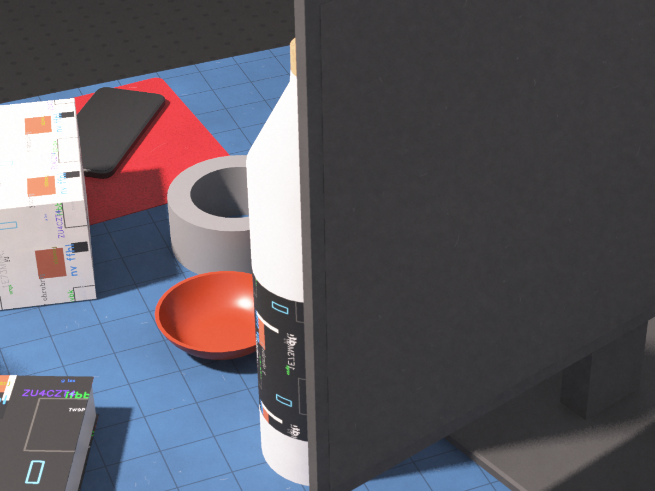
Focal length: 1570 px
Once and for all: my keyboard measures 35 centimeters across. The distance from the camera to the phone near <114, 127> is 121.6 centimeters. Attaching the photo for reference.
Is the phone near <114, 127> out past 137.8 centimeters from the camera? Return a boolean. false
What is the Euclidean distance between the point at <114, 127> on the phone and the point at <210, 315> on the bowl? 25.1 centimeters
